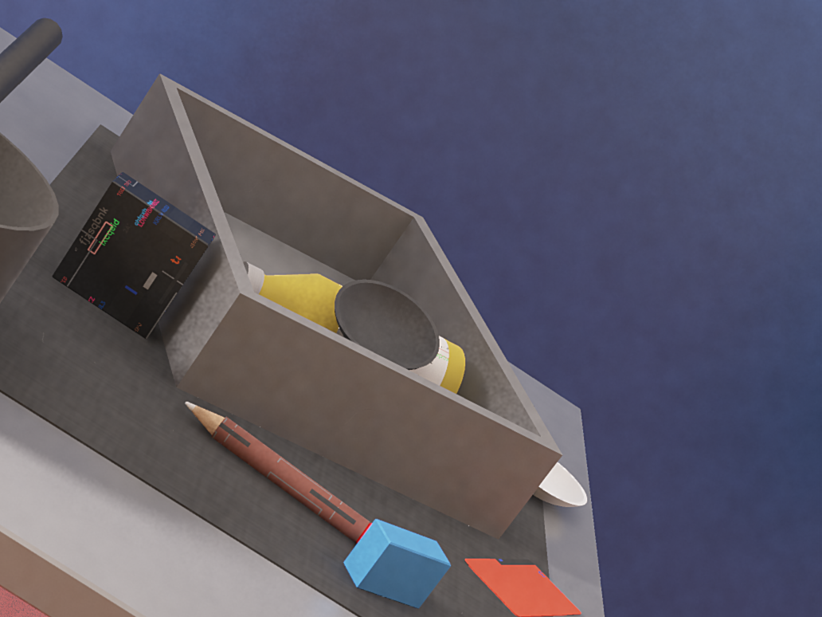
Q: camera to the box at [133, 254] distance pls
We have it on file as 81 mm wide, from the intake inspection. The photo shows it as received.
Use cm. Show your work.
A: True size = 8.1 cm (your figure)
Edges: (85, 223), (181, 286)
Apparent size = sqrt((181 - 85)^2 + (286 - 223)^2) = 115 px
Focal length: about 1970 px
Depth = focal length * true size / apparent size = 1970 * 8.1 / 115 = 138.8 cm
